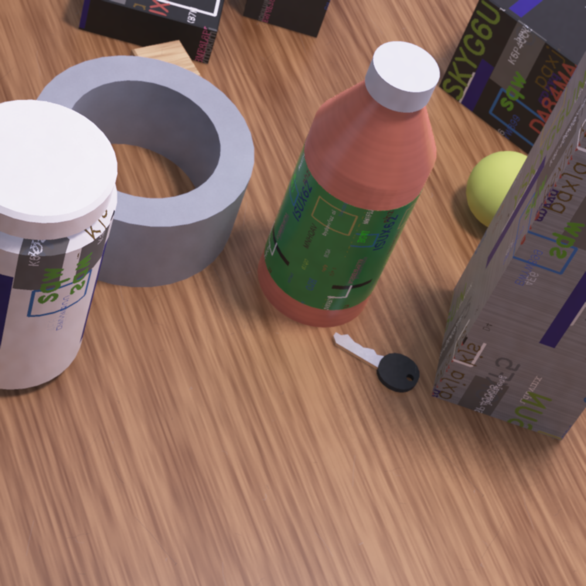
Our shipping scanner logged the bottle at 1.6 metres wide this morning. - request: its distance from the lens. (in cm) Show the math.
1.6 metres can't be right, so I'll go by the picture.
Real size ≈ 5.8 cm
Edges: (298, 156), (412, 210)
Apparent size = √((412 − 298)² + (210 − 156)²) = 126 px
Focal length ≈ 1580 px
Distance = focal length × real size ÷ apparent size = 1580 × 5.8 ÷ 126 = 72.7 cm
